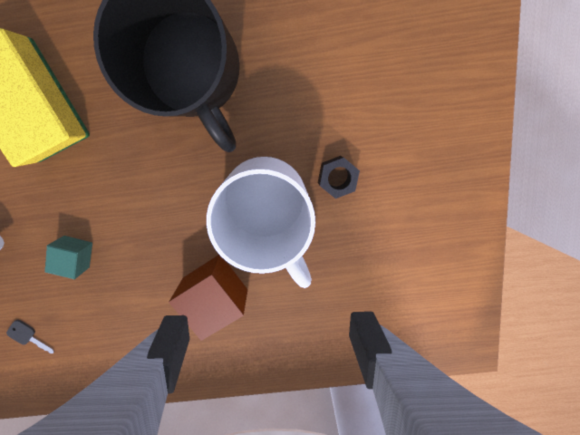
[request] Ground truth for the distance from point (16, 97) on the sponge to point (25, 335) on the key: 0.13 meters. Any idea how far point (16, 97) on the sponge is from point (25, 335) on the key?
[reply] 0.13 meters
